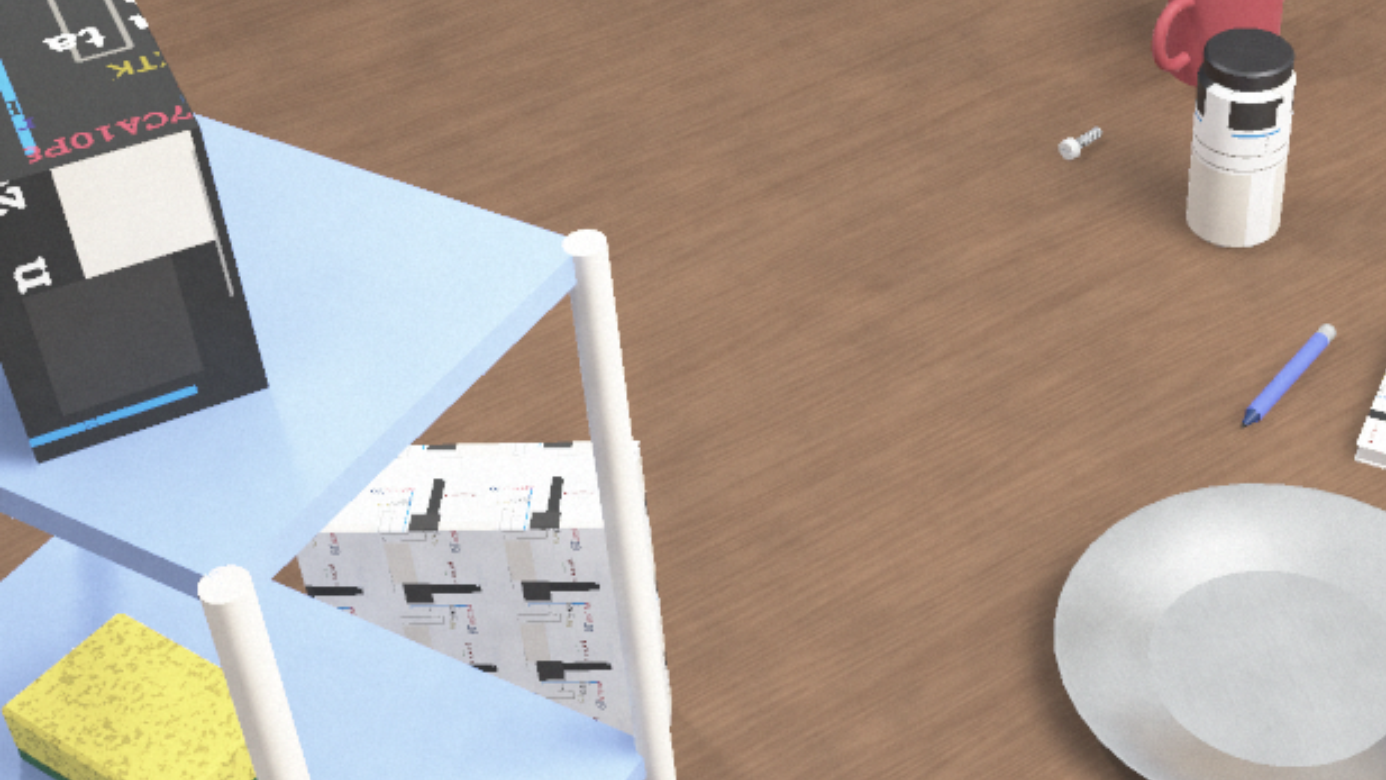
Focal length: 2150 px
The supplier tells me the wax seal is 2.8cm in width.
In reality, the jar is 6cm wide.
